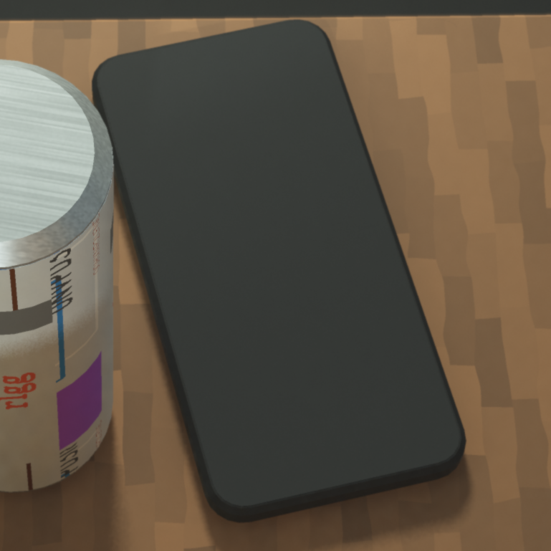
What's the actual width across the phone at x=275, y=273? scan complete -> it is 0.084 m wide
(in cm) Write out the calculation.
Real size = 8.4 cm (given)
Answer: 8.4 cm
